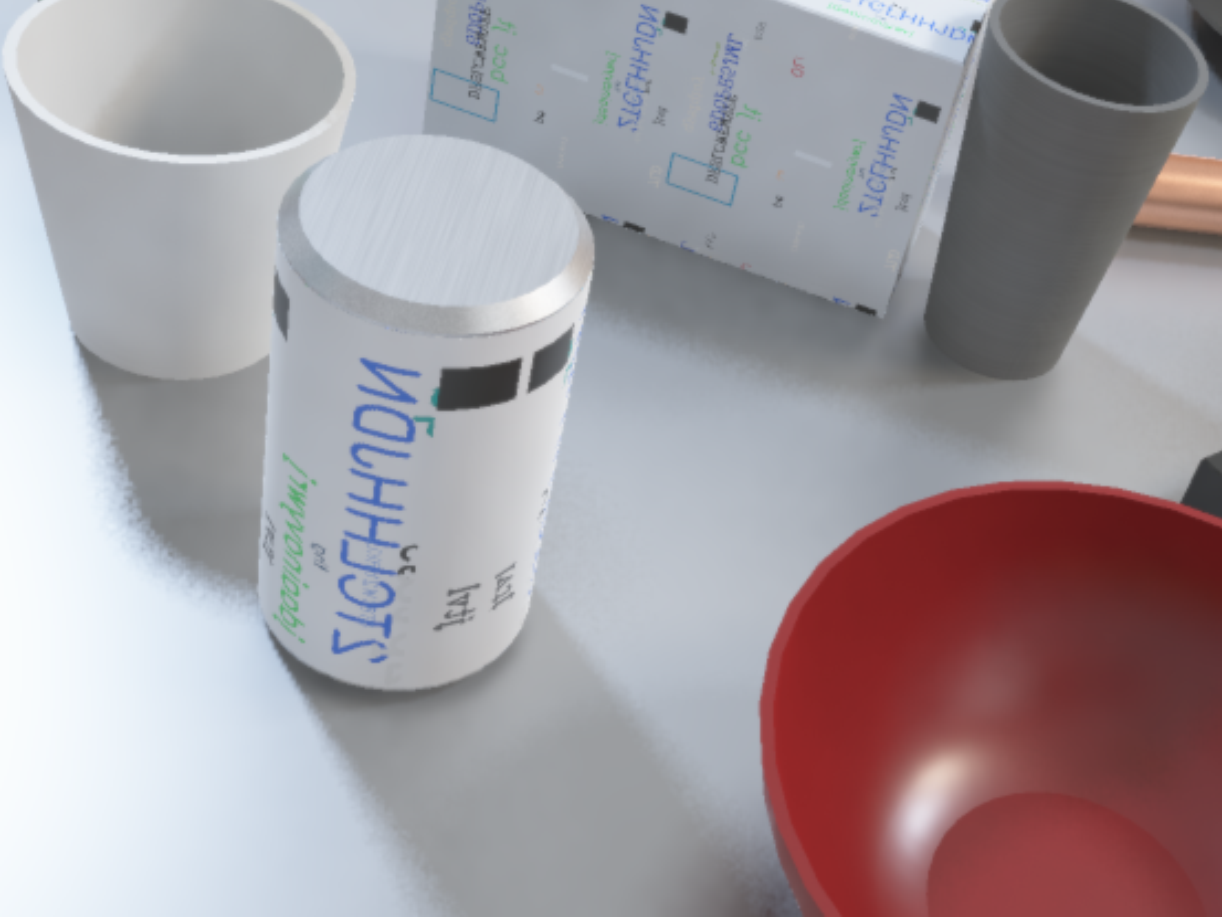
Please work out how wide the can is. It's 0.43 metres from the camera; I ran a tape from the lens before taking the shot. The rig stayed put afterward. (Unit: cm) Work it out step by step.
Depth = 43.0 cm (given)
Edges: (269, 405), (562, 421)
Apparent span = √((562 - 269)² + (421 - 405)²) = 293 px
Focal length ≈ 1950 px
Actual span = depth × apparent span / focal length = 43.0 × 293 / 1950 = 6.5 cm
